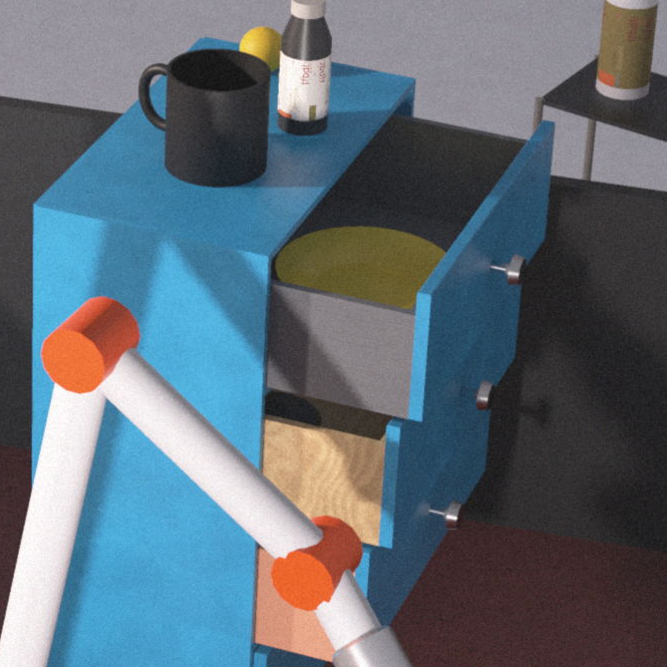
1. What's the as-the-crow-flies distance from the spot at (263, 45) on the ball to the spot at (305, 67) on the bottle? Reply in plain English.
approx 0.12 meters
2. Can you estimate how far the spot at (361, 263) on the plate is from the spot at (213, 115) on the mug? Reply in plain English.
I'd say 0.26 meters.
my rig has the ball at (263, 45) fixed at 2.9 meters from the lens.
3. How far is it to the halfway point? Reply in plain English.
Going by the figure you gave, it's 1.45 meters.
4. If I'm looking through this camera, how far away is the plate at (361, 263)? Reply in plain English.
The camera is 2.88 meters from the plate at (361, 263).
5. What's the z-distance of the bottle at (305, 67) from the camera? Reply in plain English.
It's 2.79 meters away.
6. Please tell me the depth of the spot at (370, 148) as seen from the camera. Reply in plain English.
Depth: 2.96 meters.
